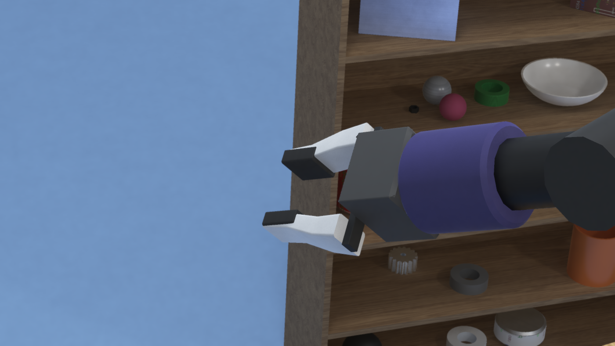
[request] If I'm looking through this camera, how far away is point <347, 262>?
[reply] 2471 millimeters
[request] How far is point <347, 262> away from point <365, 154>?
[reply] 1490 millimeters
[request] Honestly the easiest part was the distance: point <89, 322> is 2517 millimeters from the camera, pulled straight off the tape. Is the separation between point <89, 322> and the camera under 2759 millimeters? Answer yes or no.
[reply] Yes
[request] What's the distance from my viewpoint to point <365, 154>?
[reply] 966 millimeters
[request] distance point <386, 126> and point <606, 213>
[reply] 1322 millimeters
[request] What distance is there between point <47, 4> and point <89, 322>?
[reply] 1221 millimeters
